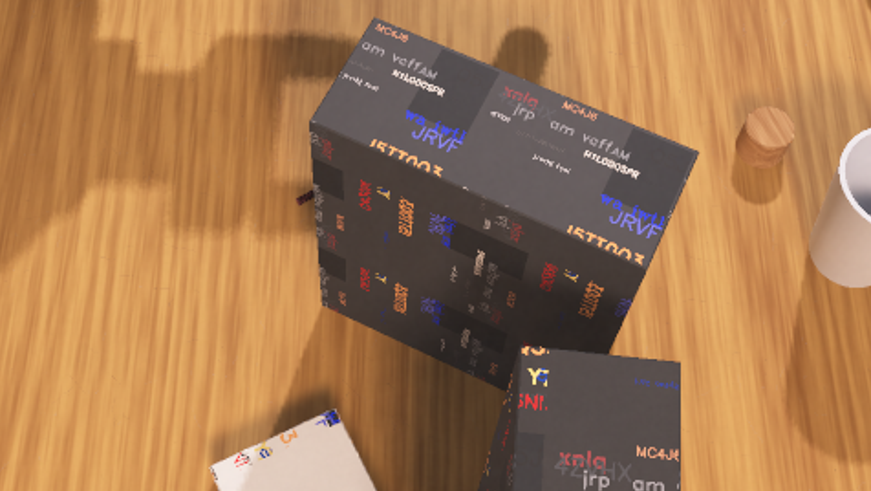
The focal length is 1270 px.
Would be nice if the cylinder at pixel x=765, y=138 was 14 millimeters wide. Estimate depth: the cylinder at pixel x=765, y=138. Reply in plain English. Maybe 744 millimeters.
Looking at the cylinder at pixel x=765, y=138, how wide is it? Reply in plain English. Maybe 27 millimeters.
